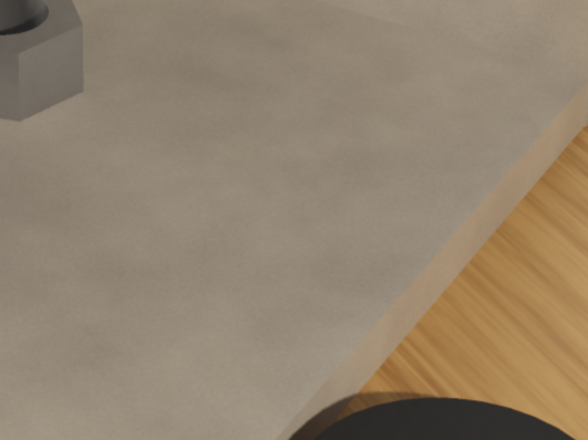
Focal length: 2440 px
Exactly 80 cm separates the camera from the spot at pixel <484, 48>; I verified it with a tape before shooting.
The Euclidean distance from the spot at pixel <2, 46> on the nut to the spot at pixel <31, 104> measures 2 cm.
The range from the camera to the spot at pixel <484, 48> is 80 cm.
